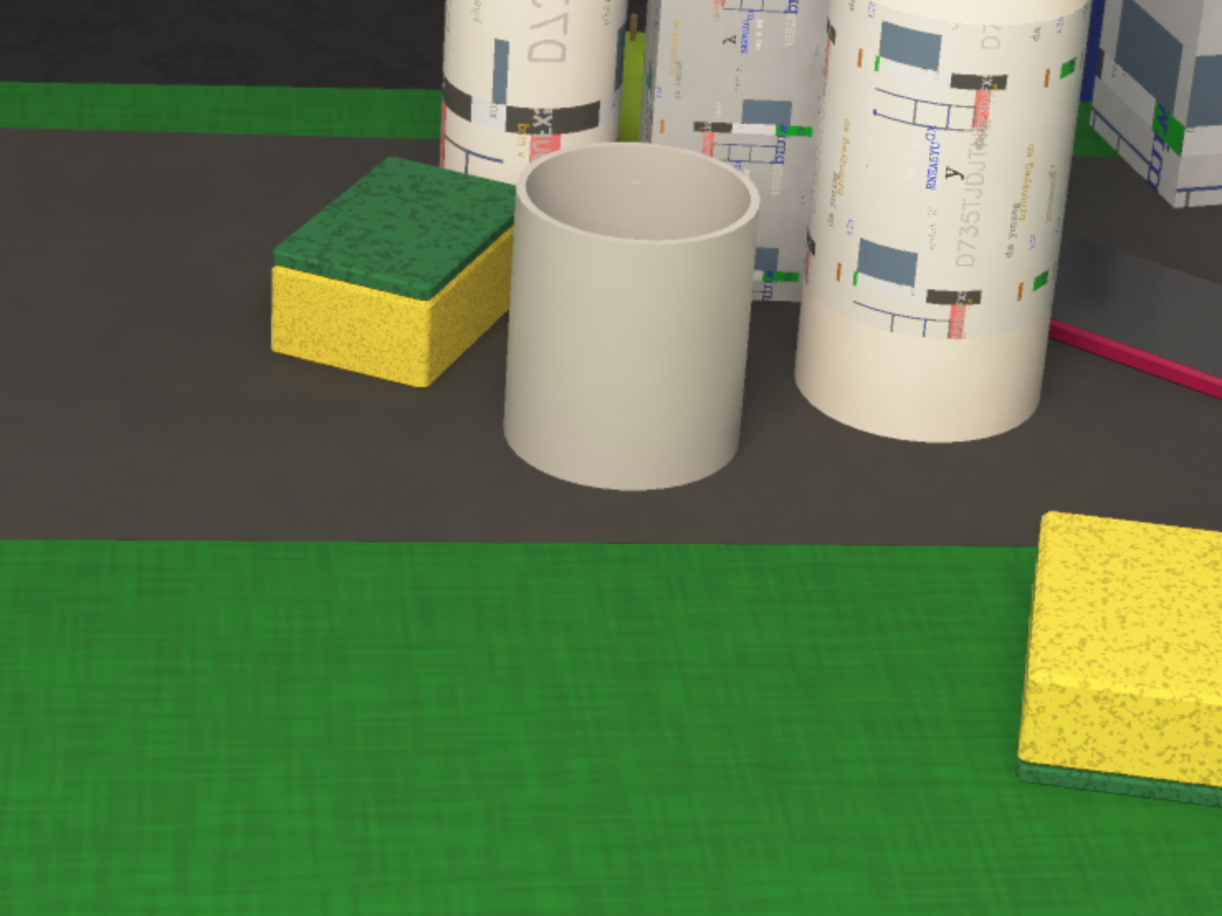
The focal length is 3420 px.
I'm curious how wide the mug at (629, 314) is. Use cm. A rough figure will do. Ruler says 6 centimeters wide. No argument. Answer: 6 centimeters
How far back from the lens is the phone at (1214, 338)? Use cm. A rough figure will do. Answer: About 96 centimeters
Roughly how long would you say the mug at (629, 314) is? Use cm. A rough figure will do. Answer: About 9 centimeters
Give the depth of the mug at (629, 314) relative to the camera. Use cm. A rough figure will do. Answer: About 85 centimeters
